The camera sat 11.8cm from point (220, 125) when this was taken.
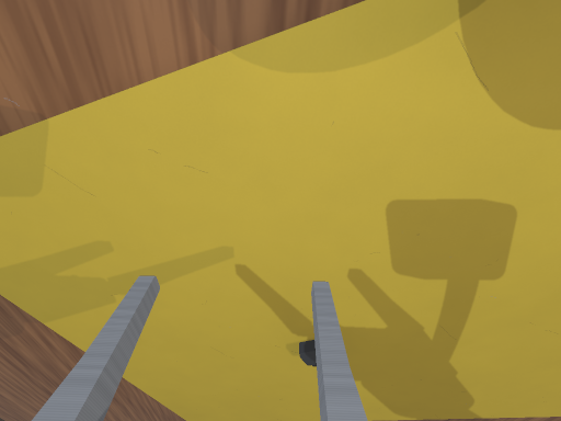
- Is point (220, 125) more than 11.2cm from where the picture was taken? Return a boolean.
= True
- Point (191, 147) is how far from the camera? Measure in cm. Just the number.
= 12.5
